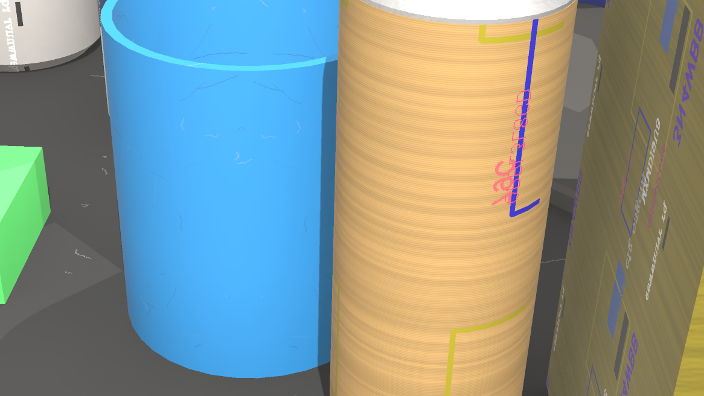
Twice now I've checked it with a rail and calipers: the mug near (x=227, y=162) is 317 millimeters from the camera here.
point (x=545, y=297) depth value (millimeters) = 402
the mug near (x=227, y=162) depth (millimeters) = 317
